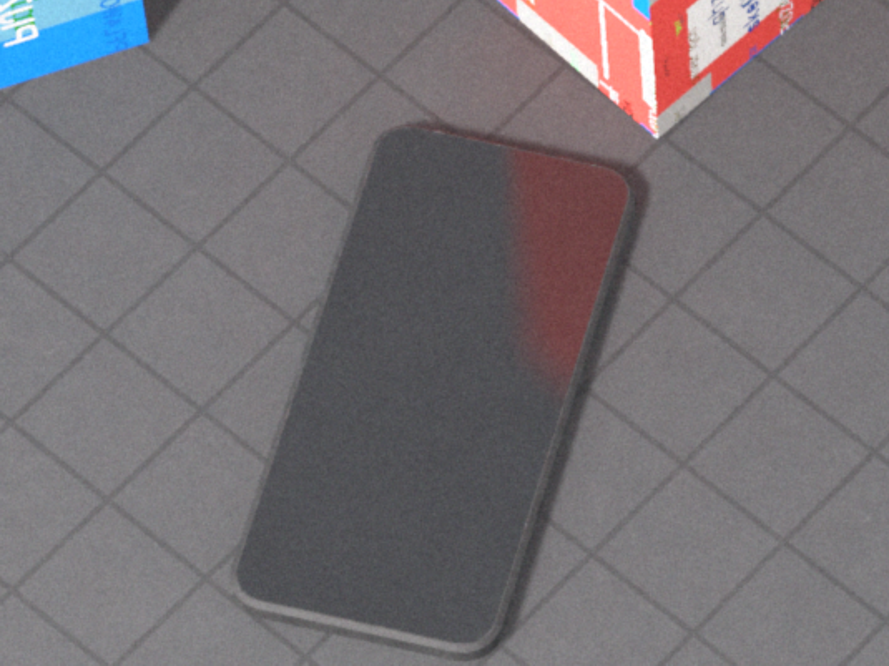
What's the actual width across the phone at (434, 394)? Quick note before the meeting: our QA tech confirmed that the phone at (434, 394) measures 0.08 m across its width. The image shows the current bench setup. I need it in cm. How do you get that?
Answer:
True size = 8.0 cm (your figure)
No estimate is needed, so the answer is 8.0 cm.
